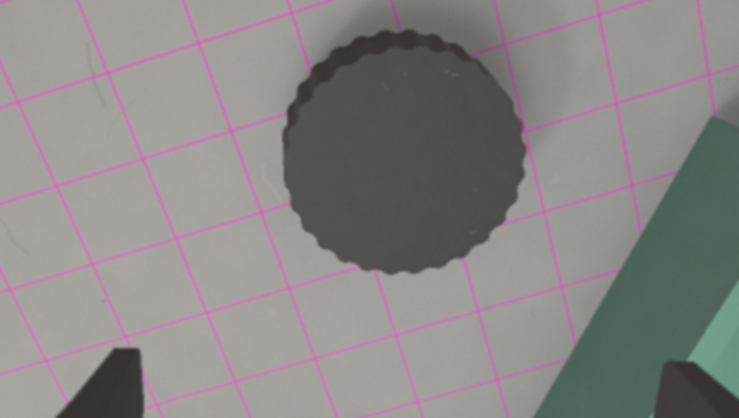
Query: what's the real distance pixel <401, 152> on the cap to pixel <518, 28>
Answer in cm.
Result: 4
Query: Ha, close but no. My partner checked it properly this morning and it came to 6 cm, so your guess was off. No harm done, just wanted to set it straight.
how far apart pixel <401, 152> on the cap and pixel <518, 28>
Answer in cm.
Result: 6
